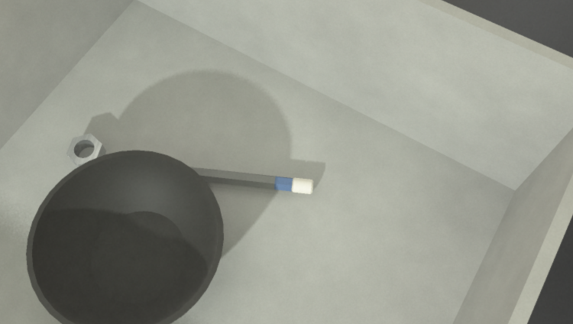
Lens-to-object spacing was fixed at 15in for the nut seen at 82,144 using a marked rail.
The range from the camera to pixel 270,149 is 15.2in.
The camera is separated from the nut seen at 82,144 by 15in.
